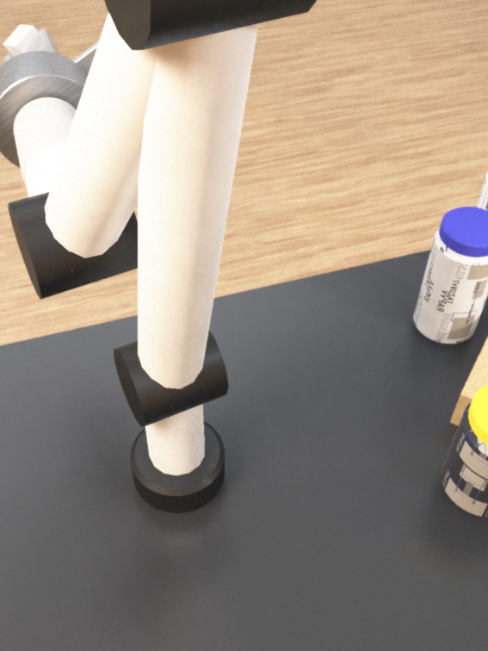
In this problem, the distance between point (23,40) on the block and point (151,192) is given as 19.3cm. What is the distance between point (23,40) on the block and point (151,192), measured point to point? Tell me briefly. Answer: Straight-line distance, point (23,40) on the block to point (151,192): 19.3cm.
